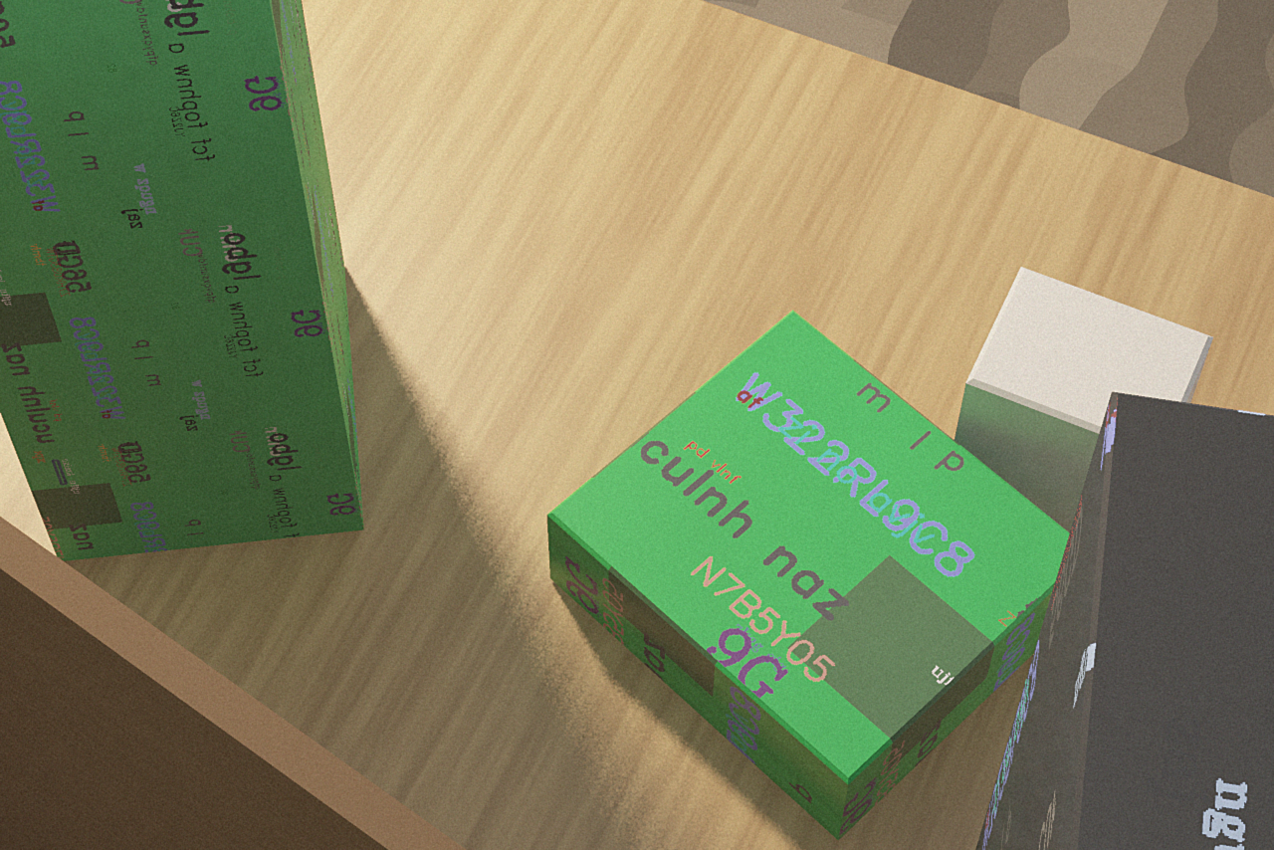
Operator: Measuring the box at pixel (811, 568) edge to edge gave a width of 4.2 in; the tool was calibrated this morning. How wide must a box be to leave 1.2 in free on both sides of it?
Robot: That comes to 6.6 in.
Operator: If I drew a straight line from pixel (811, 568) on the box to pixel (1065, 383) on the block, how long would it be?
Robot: It comes to 3.1 in.
